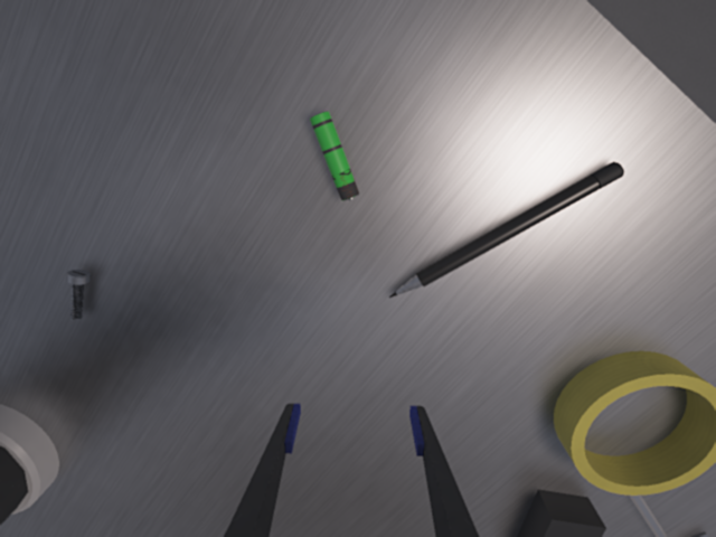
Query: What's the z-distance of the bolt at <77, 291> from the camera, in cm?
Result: 22.5
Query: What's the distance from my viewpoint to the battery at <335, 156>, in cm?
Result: 19
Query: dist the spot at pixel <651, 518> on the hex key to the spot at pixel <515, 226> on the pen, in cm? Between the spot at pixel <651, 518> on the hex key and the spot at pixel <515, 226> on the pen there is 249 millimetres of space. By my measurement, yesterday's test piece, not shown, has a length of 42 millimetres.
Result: 24.9
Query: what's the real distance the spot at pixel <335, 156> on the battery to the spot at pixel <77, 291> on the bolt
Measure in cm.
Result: 17.5
